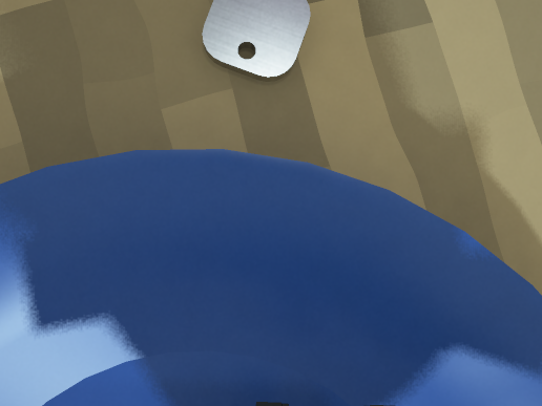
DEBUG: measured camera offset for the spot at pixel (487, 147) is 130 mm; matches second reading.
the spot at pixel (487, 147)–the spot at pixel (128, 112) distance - 79 mm
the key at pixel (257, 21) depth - 126 mm
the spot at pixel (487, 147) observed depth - 130 mm
